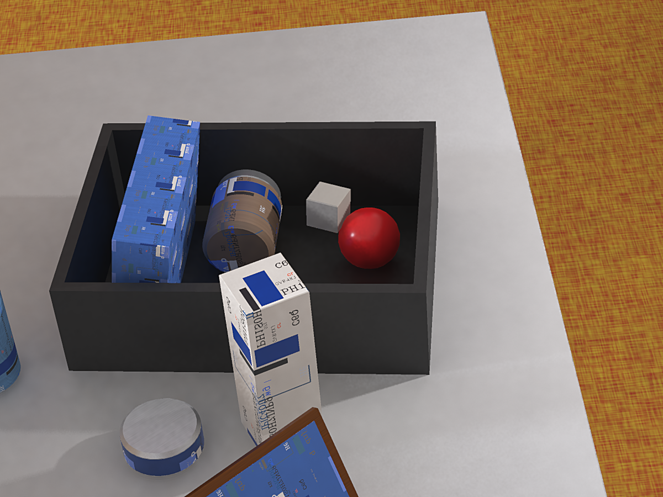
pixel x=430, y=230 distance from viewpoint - 1.72 m.
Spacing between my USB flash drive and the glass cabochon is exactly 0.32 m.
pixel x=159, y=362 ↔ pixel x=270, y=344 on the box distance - 0.24 m.
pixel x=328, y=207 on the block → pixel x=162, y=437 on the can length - 0.34 m.
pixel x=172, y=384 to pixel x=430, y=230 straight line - 0.33 m.
